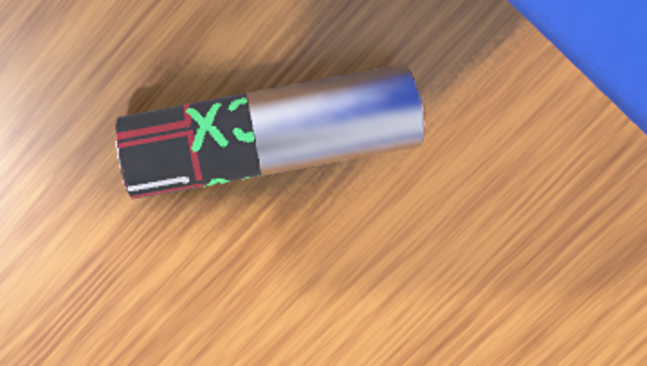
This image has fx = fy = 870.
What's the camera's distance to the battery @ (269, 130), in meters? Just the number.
0.141
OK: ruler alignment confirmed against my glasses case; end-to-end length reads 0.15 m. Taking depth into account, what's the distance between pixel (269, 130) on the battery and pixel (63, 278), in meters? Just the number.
0.051
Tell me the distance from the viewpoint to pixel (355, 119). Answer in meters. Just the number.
0.143
